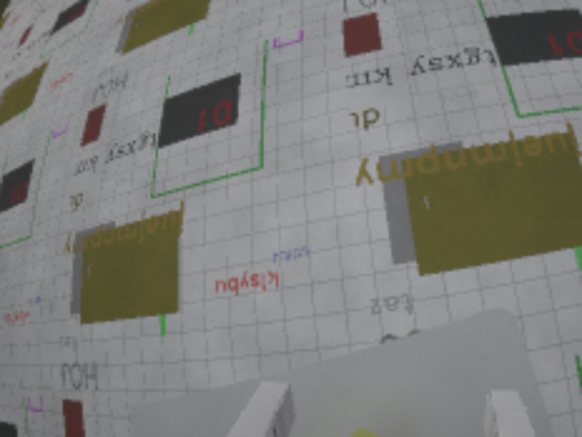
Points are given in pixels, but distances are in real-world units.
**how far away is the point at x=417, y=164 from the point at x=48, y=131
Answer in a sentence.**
I'd say 452 mm.

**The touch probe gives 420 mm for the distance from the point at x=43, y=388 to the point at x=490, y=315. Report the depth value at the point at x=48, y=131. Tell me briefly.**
Depth: 497 mm.

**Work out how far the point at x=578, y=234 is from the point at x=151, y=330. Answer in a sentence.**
It comes to 326 mm.

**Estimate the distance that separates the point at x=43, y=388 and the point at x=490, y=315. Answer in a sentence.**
I get 420 mm.

